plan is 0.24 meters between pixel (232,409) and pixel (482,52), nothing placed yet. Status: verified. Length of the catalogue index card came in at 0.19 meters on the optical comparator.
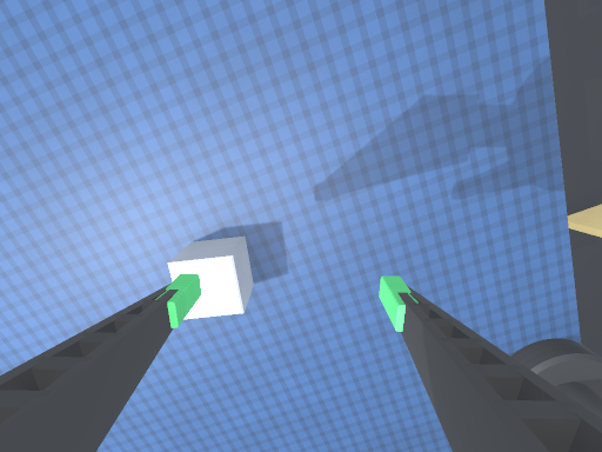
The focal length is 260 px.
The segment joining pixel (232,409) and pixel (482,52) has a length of 0.33 meters.
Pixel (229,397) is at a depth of 0.23 meters.
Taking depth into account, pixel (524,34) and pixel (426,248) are 0.14 meters apart.
